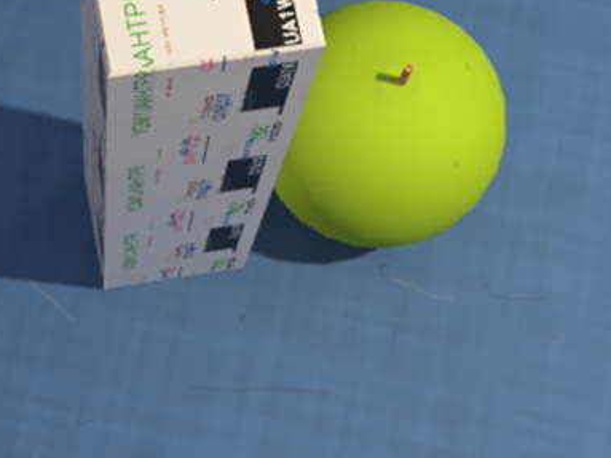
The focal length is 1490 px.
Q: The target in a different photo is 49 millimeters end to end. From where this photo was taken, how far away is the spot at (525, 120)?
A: It's roughly 498 millimeters from the lens.
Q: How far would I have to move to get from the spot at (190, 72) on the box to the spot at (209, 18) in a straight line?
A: Estimated: 12 millimeters.
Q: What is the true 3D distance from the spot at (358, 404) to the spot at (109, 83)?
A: approx 192 millimeters
